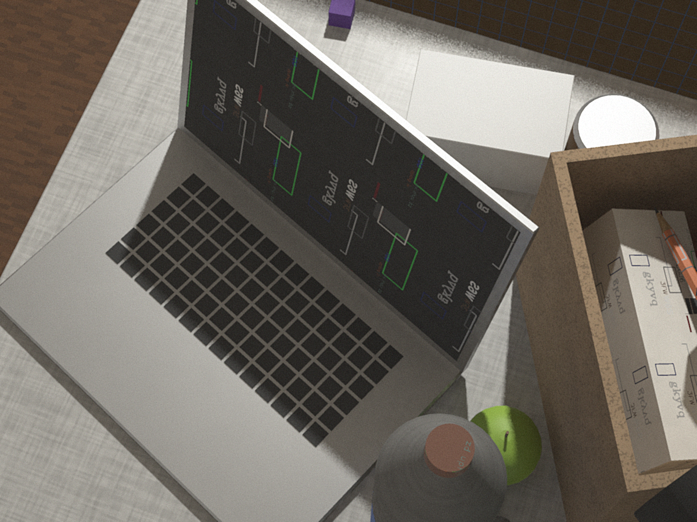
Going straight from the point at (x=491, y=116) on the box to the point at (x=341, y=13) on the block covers 203 mm.
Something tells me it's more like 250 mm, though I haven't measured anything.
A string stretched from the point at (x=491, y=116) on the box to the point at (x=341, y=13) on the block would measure 203 mm.
